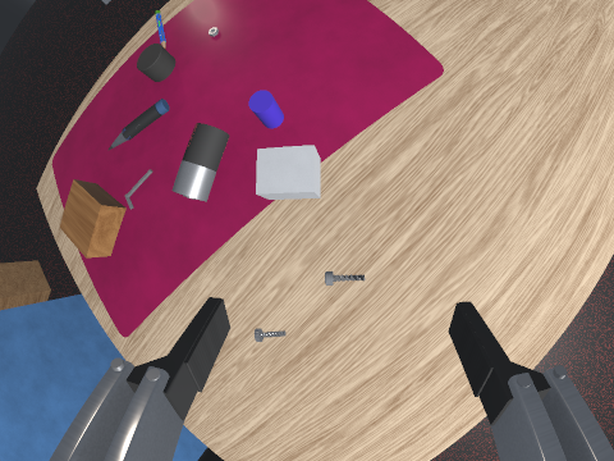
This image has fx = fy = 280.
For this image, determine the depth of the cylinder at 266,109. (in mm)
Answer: 203 mm
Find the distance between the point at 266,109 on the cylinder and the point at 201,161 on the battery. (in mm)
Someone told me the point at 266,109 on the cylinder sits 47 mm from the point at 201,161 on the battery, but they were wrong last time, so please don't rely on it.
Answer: 67 mm
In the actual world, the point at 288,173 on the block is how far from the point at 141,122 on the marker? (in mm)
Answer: 184 mm
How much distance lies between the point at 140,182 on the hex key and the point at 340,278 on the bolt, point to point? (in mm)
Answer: 222 mm
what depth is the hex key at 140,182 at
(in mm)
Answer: 259 mm
